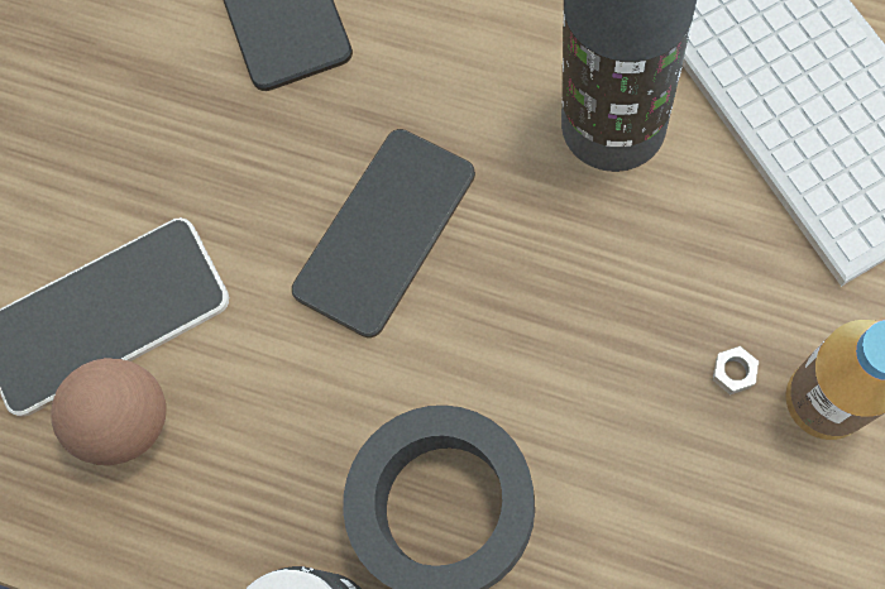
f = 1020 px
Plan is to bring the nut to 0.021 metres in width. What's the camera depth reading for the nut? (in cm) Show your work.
True span ≈ 2.7 cm
Edges: (714, 368), (755, 373)
Apparent span = √((755 − 714)² + (373 − 368)²) = 41 px
Depth = focal length × true span ÷ apparent span = 1020 × 2.7 ÷ 41 = 67.2 cm
